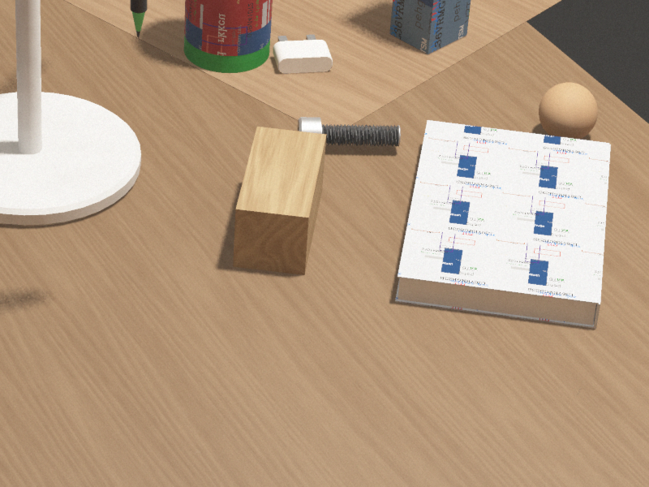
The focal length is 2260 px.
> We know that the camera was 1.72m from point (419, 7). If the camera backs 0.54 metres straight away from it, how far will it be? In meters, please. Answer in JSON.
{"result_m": 2.26}
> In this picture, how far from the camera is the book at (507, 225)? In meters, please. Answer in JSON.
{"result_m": 1.52}
